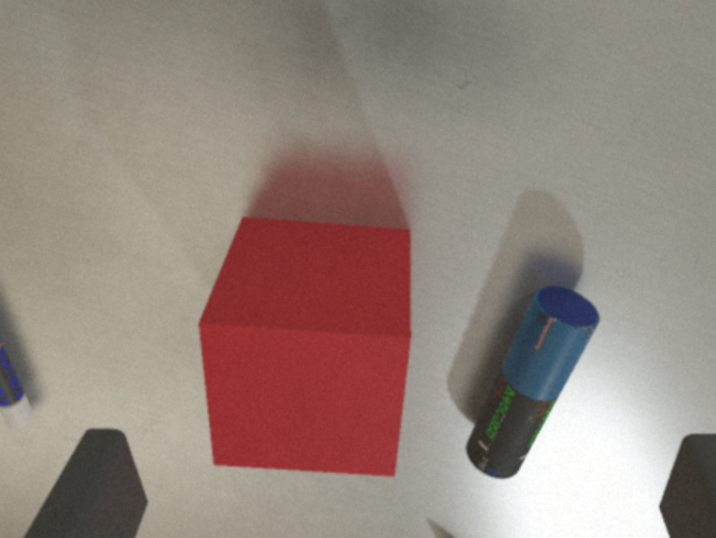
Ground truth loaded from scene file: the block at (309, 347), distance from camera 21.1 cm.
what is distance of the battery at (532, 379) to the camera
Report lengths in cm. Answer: around 26.5 cm
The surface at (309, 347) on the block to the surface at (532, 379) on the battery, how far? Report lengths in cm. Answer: around 10.2 cm
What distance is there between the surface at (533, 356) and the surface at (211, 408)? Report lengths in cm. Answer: around 12.2 cm
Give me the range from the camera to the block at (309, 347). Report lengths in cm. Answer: 21.1 cm
